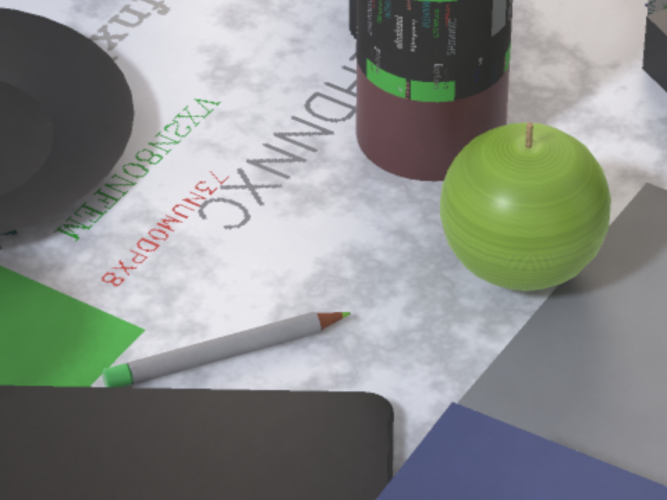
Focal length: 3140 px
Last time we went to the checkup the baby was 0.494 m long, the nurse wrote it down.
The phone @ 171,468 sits 1.102 m from the camera.
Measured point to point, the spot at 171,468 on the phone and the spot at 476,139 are 0.174 m apart.
